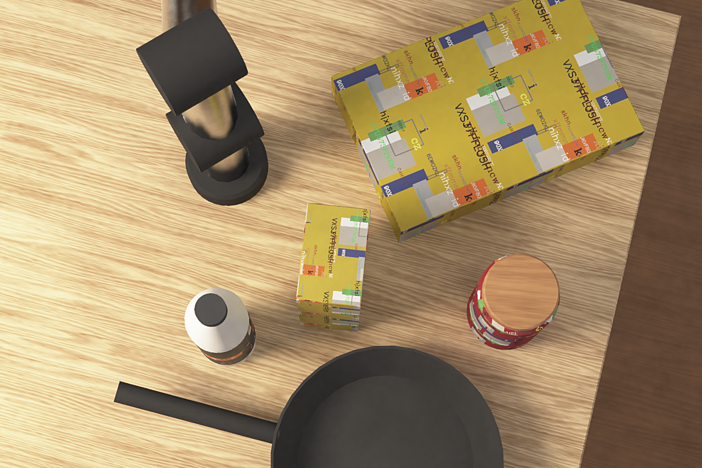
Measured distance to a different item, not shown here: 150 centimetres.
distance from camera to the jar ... 123.6 centimetres
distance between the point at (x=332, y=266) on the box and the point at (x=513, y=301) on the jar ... 18.2 centimetres
